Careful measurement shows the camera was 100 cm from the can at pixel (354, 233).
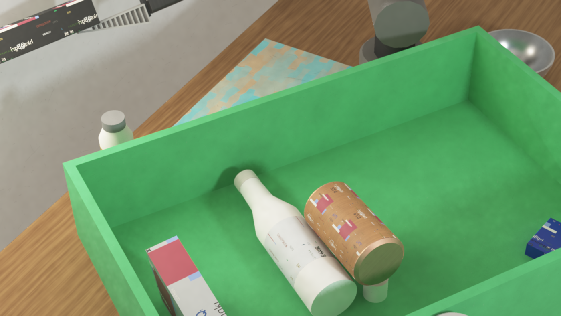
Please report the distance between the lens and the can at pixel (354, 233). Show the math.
Depth ≈ 100.0 cm, as given
So the depth is 100.0 cm.
